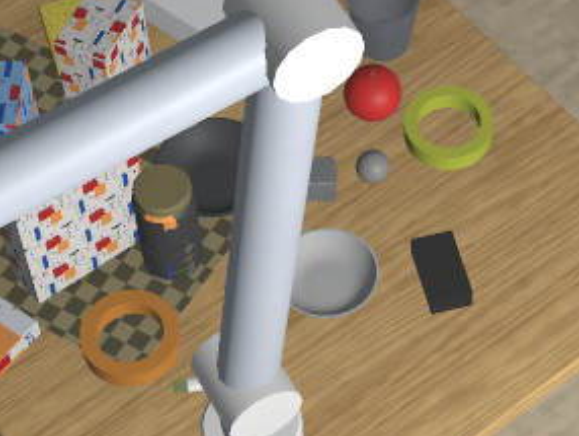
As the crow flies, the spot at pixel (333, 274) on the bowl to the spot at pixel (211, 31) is 0.7 metres.
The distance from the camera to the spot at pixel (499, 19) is 3.53 metres.
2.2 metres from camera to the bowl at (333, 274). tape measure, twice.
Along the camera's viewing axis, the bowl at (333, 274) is 2.2 metres out.
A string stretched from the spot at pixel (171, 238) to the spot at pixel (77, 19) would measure 0.27 metres.
